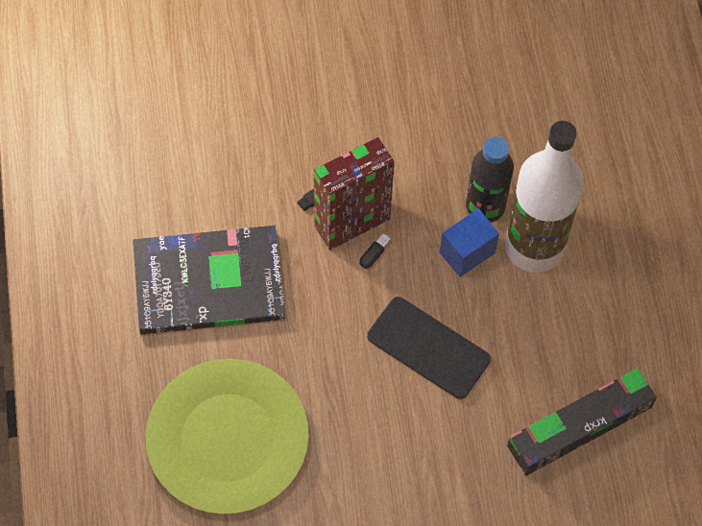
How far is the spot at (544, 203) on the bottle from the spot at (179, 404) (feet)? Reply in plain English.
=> Straight-line distance, the spot at (544, 203) on the bottle to the spot at (179, 404): 1.6 feet.
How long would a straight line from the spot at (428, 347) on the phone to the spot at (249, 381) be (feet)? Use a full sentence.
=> Going straight from the spot at (428, 347) on the phone to the spot at (249, 381) covers 0.7 feet.
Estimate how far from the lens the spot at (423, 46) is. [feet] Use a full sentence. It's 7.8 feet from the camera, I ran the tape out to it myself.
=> The camera sees the spot at (423, 46) at a depth of 7.8 feet.
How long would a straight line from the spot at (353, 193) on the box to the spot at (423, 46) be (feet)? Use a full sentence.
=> Measured in 3D, the distance from the spot at (353, 193) on the box to the spot at (423, 46) is 1.1 feet.
